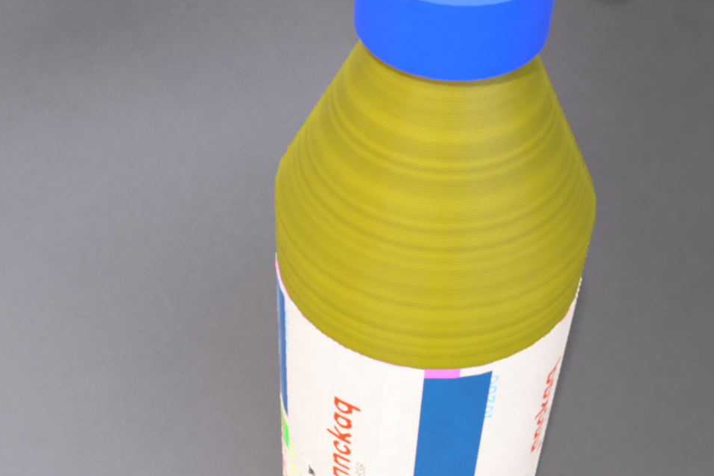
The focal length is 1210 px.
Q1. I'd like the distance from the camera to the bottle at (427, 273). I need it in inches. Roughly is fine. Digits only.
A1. 8

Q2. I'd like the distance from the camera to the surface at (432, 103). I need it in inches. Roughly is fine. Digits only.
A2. 7

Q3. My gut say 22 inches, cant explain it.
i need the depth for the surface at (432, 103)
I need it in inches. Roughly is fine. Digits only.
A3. 7

